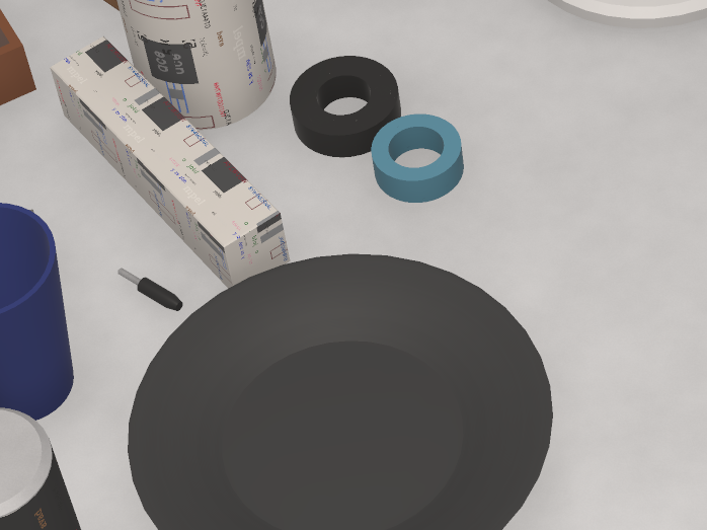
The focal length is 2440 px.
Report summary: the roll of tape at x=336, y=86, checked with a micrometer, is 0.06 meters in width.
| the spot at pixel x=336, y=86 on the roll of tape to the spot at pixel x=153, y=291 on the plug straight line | 0.17 meters. |
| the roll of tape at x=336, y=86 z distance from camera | 1.37 meters. |
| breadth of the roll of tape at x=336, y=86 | 0.06 meters. |
